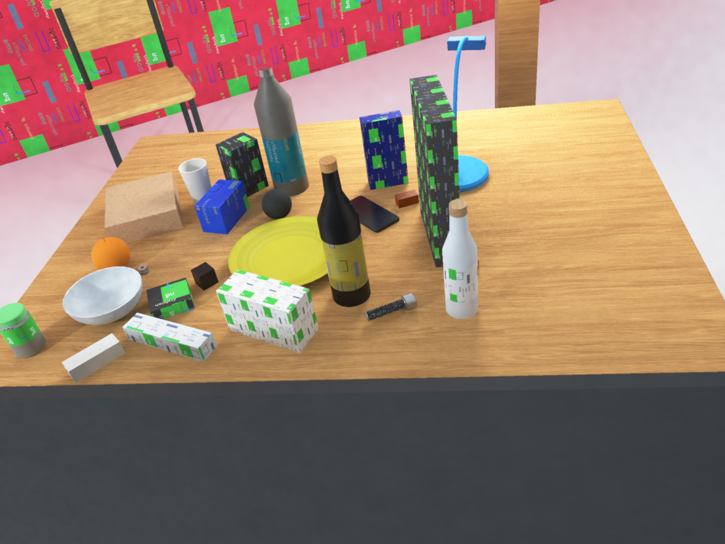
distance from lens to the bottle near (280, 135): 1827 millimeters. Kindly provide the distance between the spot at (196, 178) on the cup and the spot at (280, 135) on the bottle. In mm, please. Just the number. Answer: 282
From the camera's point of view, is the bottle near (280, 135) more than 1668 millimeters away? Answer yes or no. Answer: Yes.
